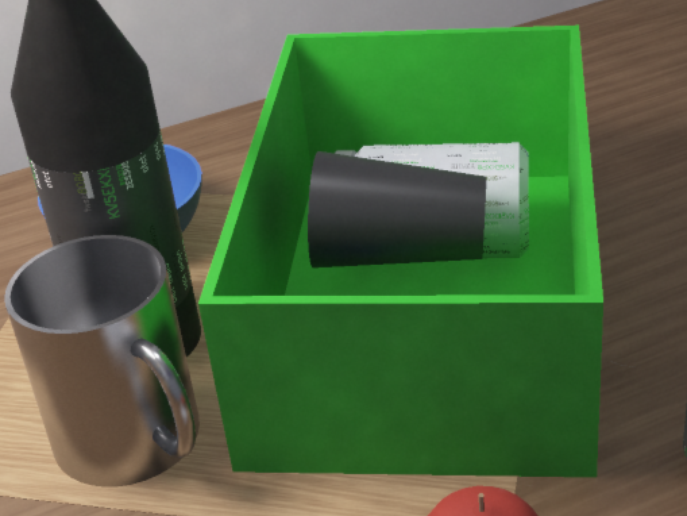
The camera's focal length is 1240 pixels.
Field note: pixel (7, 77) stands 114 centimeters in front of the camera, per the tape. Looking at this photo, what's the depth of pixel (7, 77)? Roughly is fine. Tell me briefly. According to the information above, 114 centimeters.
